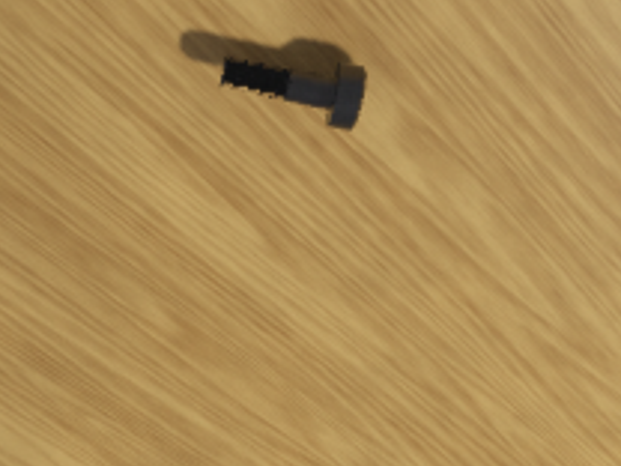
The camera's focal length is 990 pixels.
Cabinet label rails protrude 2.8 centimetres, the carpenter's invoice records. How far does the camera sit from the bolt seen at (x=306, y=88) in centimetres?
34.8 centimetres from the camera.
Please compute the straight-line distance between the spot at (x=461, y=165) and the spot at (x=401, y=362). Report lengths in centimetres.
Straight line: 10.6 centimetres.
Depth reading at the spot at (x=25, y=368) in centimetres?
The spot at (x=25, y=368) sits about 45.2 centimetres away.
